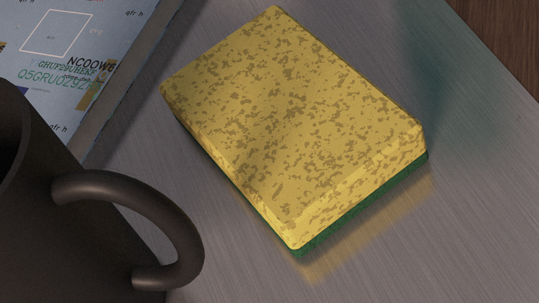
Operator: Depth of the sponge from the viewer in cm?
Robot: around 33.3 centimeters
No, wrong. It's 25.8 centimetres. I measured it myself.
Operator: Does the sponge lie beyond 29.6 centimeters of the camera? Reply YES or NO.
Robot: NO
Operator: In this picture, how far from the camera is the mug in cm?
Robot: around 20.9 centimeters
